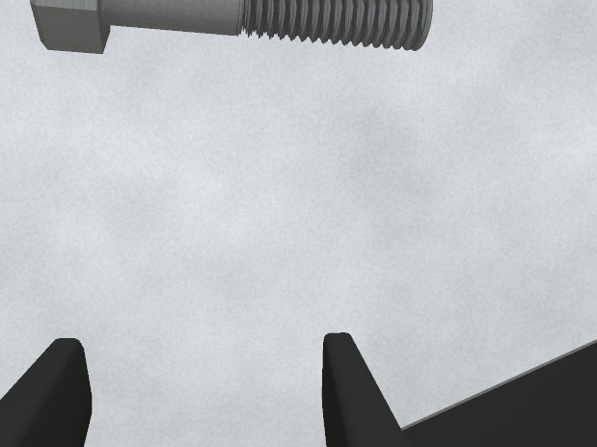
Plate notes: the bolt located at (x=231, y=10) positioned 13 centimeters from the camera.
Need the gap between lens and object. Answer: 13 centimeters
